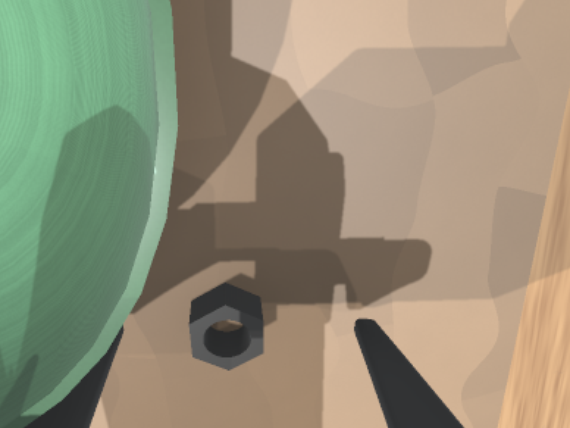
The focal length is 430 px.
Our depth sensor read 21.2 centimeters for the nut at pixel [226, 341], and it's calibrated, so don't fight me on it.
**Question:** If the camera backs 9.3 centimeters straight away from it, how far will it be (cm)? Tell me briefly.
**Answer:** That comes to 30.5 centimeters.

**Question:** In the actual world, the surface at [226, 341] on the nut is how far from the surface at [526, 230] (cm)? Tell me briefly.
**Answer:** I get 15.1 centimeters.

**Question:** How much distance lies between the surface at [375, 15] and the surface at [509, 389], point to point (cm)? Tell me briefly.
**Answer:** It comes to 21.9 centimeters.

